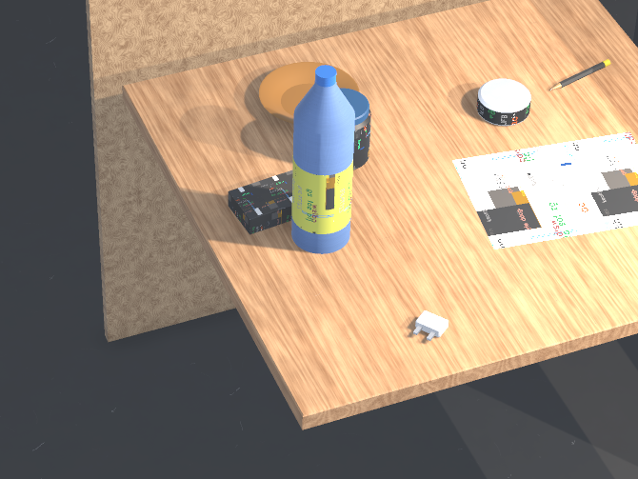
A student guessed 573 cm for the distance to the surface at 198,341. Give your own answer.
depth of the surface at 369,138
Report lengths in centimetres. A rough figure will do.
roughly 352 cm
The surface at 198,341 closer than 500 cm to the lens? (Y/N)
Y
